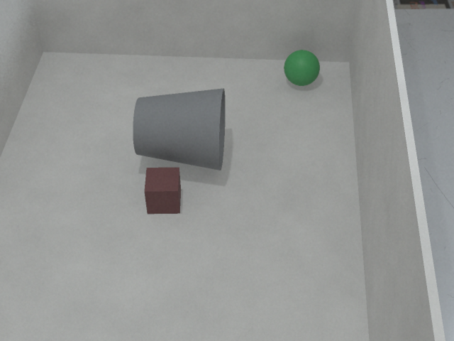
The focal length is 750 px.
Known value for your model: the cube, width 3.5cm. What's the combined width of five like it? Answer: It works out to 17.5cm.
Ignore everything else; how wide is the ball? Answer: 4.1cm wide.
